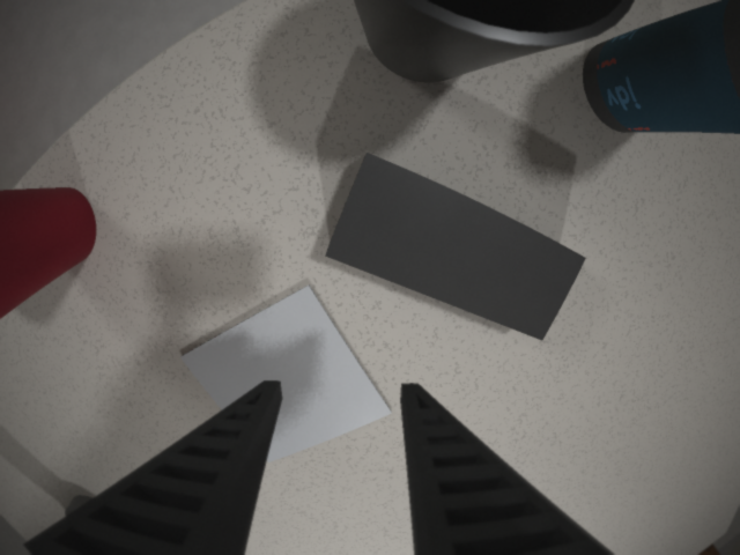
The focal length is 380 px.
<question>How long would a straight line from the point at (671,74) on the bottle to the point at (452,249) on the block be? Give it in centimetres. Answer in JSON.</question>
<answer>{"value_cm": 12.5}</answer>
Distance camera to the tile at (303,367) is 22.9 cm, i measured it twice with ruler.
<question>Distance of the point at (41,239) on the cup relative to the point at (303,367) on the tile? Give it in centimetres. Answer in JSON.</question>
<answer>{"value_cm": 17}</answer>
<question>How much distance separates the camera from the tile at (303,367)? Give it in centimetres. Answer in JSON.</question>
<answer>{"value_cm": 22.9}</answer>
